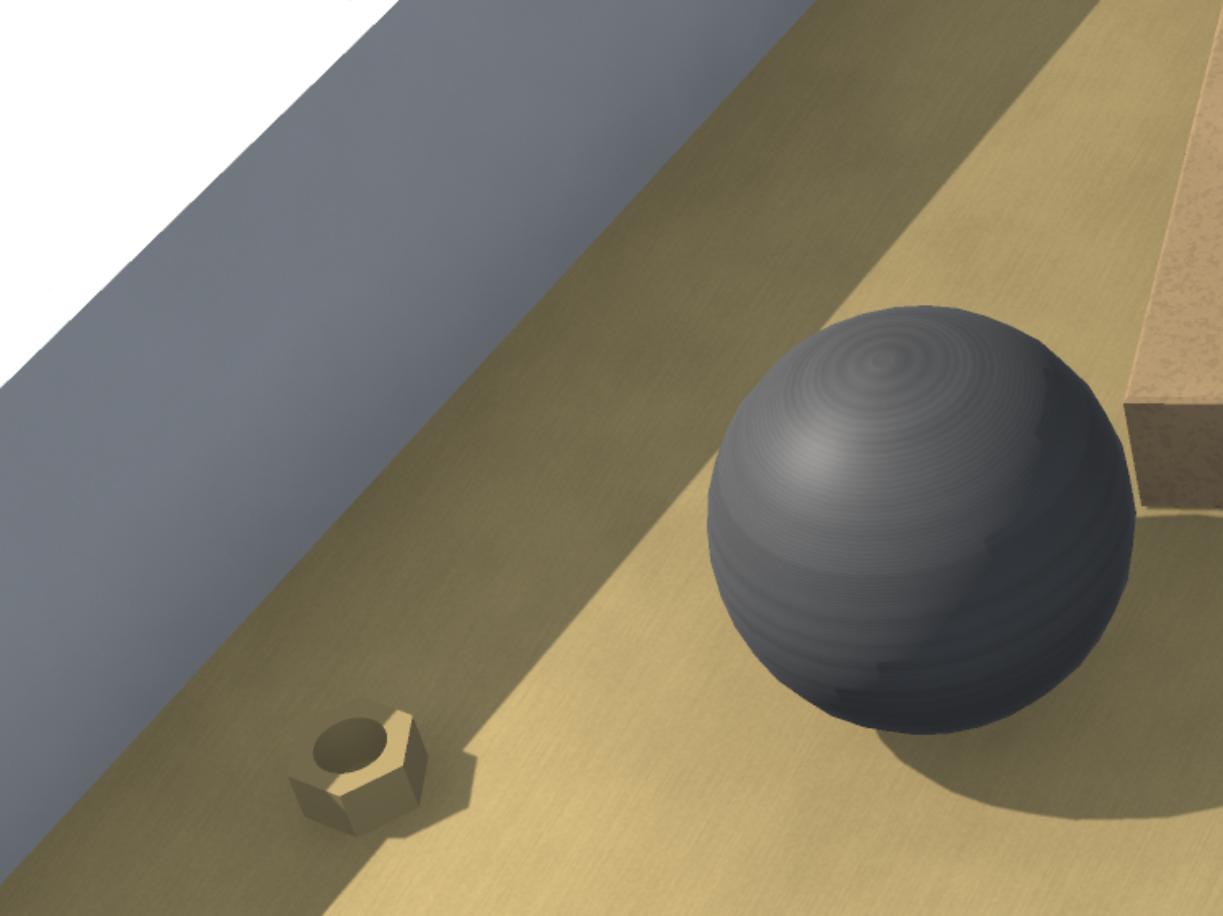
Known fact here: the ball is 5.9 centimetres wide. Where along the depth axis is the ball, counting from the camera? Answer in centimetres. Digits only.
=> 50.3
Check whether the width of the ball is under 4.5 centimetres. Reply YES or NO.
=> NO
